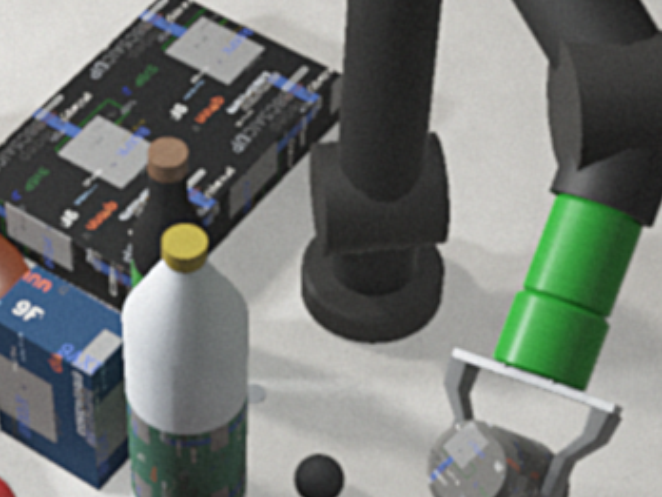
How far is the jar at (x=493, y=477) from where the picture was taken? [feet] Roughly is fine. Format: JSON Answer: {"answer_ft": 5}
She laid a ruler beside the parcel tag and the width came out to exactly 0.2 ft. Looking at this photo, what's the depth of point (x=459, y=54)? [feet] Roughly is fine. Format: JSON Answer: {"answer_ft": 7}
